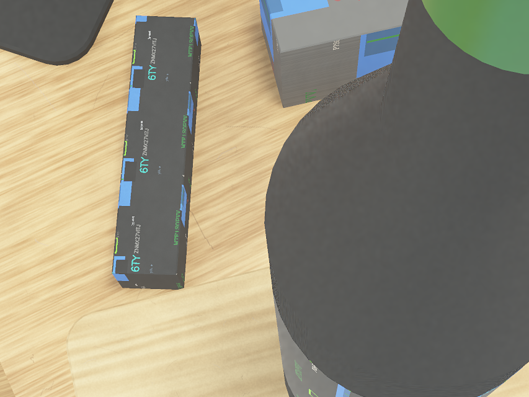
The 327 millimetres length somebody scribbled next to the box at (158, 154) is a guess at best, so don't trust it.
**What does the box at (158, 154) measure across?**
45 millimetres

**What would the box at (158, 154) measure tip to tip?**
186 millimetres

